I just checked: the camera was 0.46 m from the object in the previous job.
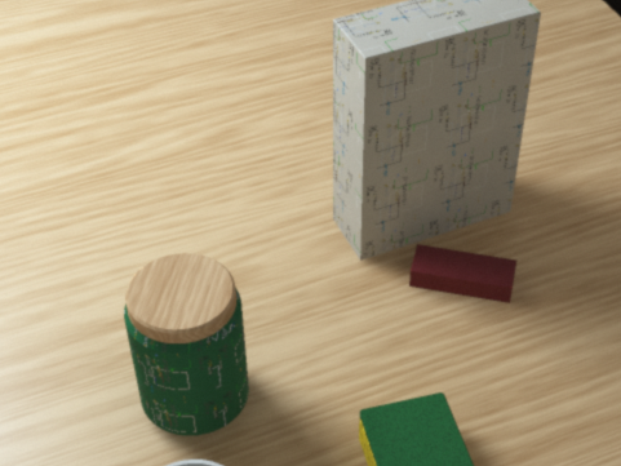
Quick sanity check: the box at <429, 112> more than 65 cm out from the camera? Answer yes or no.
Yes
